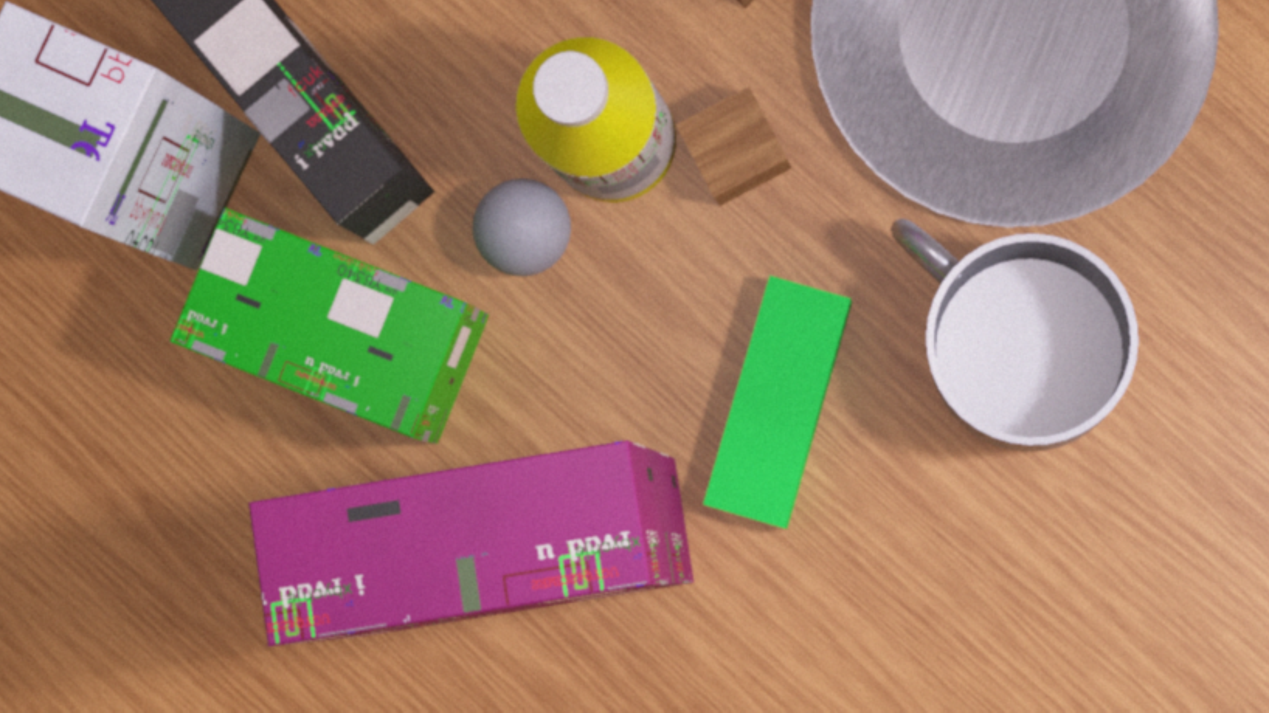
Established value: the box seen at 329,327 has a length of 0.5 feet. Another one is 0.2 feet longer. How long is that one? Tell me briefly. That comes to 0.7 feet.
